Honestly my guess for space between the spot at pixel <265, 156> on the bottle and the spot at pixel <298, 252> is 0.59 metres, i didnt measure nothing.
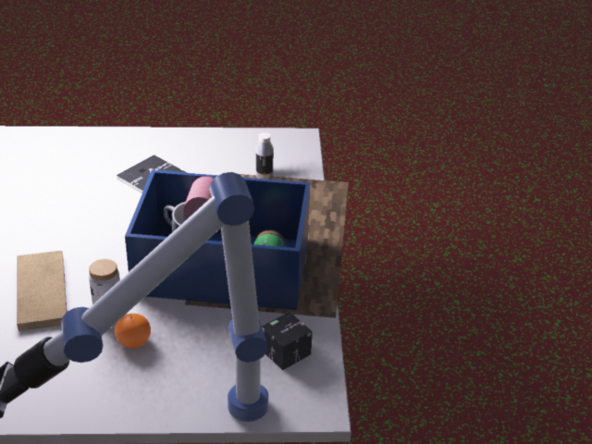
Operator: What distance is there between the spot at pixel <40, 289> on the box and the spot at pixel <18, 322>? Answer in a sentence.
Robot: The distance from the spot at pixel <40, 289> on the box to the spot at pixel <18, 322> is 0.11 metres.
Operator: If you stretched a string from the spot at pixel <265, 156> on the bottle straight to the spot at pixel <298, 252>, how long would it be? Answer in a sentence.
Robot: As the crow flies, the spot at pixel <265, 156> on the bottle to the spot at pixel <298, 252> is 0.53 metres.
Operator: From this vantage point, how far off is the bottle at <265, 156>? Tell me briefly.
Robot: The depth of the bottle at <265, 156> is 2.45 metres.
